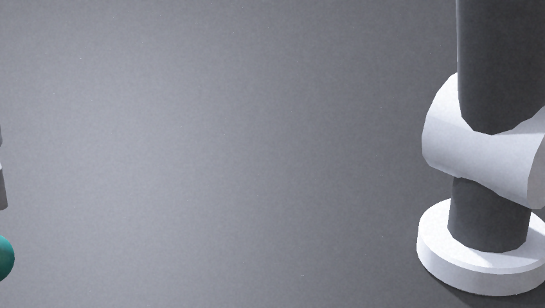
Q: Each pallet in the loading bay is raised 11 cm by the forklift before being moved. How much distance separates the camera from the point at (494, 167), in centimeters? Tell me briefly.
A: 75.5 cm.
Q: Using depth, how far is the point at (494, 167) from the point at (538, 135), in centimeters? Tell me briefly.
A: ~5.1 cm
